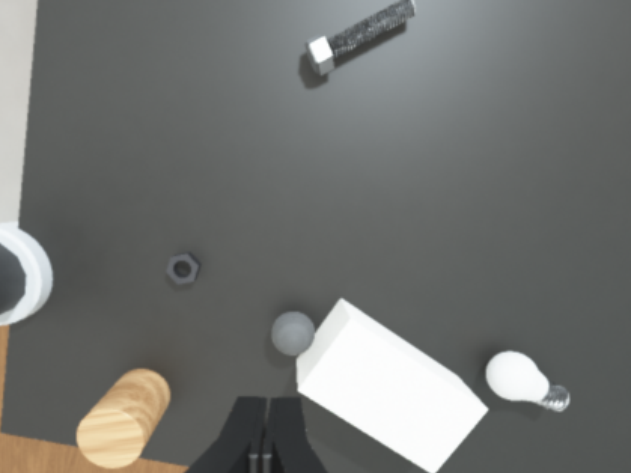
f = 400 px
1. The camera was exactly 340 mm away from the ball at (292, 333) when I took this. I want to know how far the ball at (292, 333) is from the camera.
340 mm.
